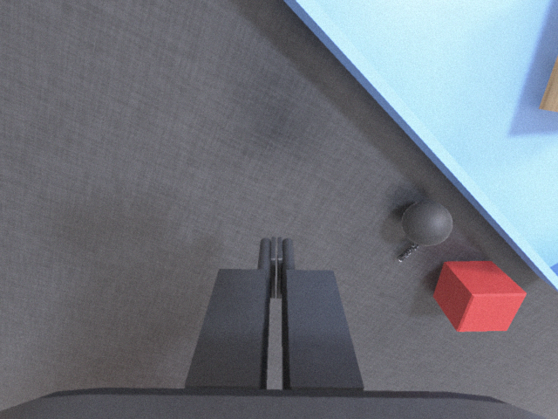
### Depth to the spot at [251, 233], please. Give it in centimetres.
21.8 cm

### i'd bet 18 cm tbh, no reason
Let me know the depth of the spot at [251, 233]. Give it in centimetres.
21.8 cm

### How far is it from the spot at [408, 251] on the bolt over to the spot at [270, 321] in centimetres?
14 cm

